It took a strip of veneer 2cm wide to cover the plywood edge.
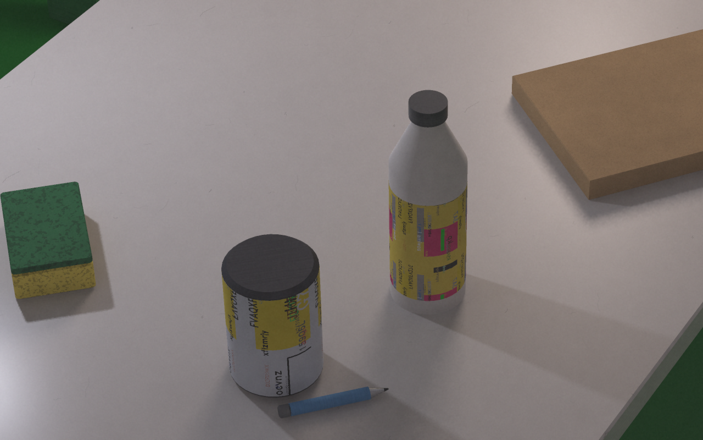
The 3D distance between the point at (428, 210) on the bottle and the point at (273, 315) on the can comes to 15cm.
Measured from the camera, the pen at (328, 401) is 164cm away.
